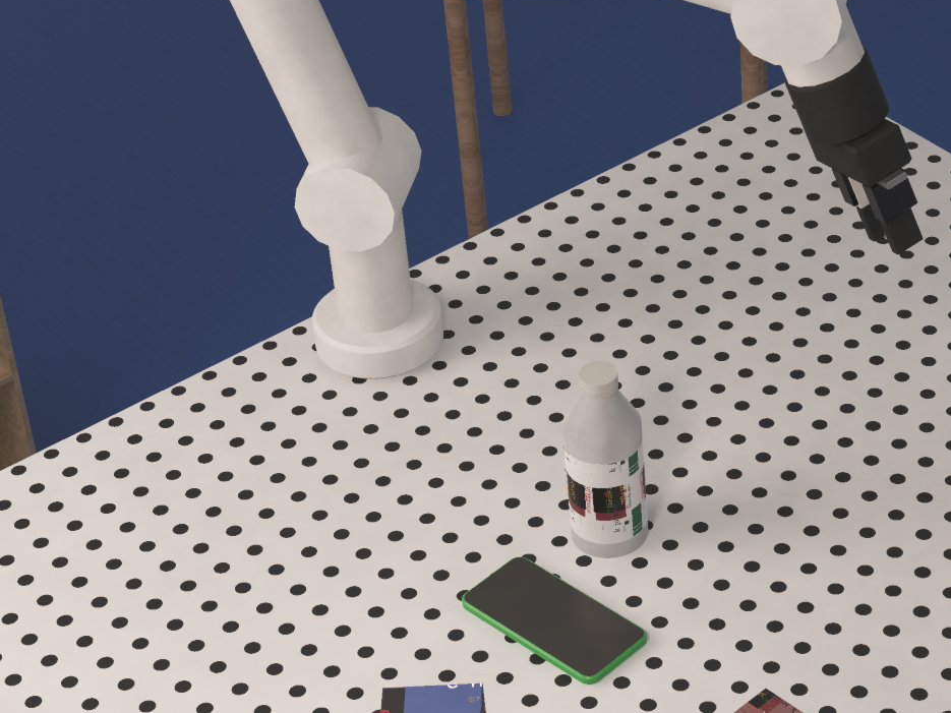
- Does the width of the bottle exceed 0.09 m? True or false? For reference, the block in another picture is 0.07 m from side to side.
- false
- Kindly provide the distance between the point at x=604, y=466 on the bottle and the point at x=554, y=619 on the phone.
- Close to 0.12 m.
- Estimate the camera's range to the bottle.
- Its depth is about 2.14 m.
